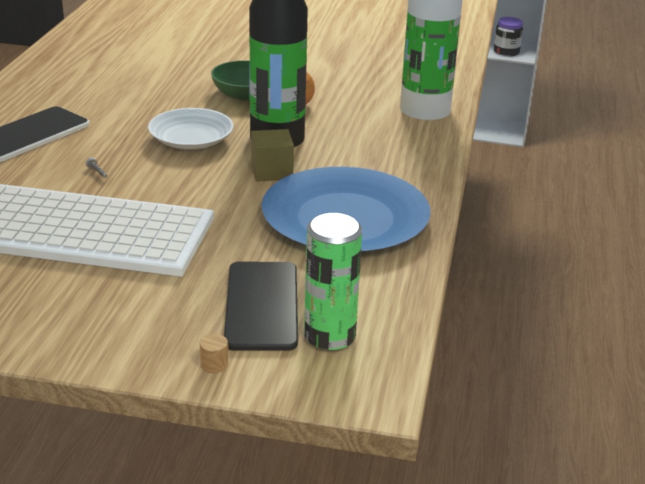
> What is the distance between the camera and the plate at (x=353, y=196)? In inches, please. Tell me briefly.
Around 51.5 inches.
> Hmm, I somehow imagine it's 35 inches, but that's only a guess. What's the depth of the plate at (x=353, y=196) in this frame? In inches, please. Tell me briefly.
51.5 inches or so.
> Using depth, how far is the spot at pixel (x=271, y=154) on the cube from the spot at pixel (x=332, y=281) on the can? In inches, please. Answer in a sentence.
That's roughly 14.5 inches.
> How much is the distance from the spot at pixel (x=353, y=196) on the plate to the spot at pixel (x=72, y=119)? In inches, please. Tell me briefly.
About 16.9 inches apart.
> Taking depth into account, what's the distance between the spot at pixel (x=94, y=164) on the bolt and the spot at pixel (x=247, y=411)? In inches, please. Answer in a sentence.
I'd say 20 inches.
